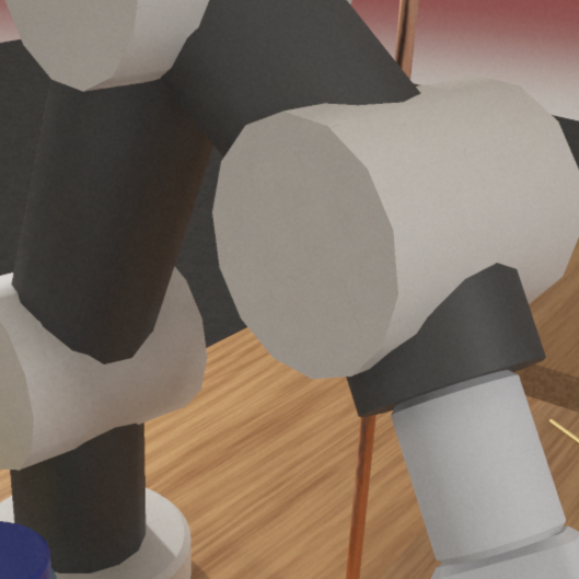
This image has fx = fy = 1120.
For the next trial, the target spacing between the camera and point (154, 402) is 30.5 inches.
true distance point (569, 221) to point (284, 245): 4.5 inches
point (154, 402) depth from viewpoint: 23.7 inches
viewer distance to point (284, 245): 16.5 inches
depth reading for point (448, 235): 15.5 inches
